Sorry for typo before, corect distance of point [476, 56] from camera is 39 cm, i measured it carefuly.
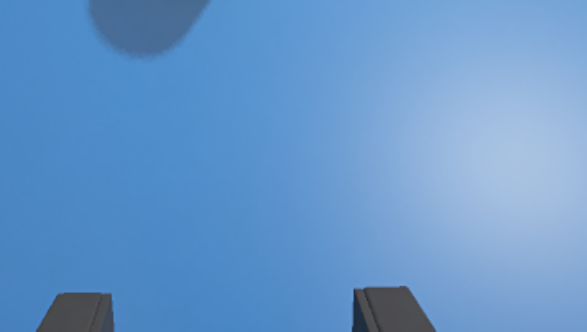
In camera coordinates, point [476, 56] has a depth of 39 cm.
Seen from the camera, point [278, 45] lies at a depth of 38 cm.
